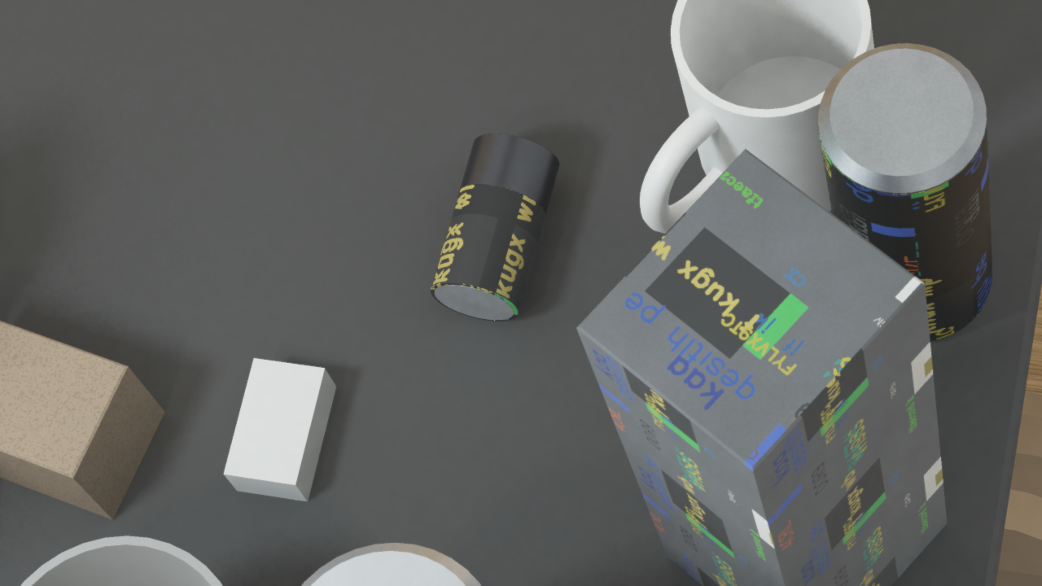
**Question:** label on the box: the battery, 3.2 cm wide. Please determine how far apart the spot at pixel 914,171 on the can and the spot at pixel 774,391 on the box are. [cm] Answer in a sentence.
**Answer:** The Euclidean distance from the spot at pixel 914,171 on the can to the spot at pixel 774,391 on the box measures 13.3 cm.

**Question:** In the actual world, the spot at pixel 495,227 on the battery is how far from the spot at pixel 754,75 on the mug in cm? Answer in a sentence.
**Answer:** Going straight from the spot at pixel 495,227 on the battery to the spot at pixel 754,75 on the mug covers 11.7 cm.

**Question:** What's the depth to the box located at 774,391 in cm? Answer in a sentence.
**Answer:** The camera depth at the box located at 774,391 is 75 cm.

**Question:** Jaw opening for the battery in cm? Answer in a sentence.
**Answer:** The span of the battery from edge to edge is 3.2 cm.

